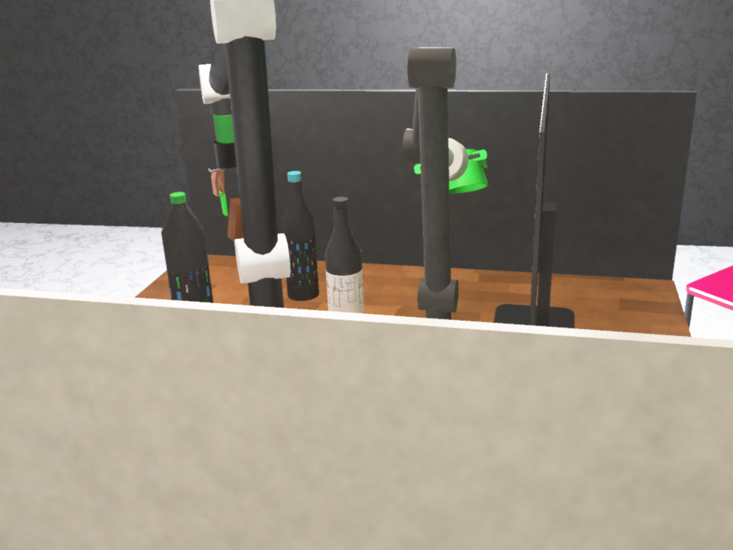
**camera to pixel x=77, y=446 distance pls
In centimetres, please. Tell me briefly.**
The scene depth at pixel x=77, y=446 is 119.8 cm.

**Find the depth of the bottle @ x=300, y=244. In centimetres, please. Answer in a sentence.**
Relative to the camera, the bottle @ x=300, y=244 sits at a depth of 176.5 cm.

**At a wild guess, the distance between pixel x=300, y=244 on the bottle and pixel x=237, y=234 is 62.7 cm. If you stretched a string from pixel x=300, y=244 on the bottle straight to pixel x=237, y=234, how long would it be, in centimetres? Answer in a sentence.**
Going straight from pixel x=300, y=244 on the bottle to pixel x=237, y=234 covers 32.8 cm.

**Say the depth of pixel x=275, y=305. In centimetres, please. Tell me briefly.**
Pixel x=275, y=305 has a depth from the camera of 158 cm.

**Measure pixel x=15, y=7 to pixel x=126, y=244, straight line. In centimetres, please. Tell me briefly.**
Going straight from pixel x=15, y=7 to pixel x=126, y=244 covers 158.7 cm.

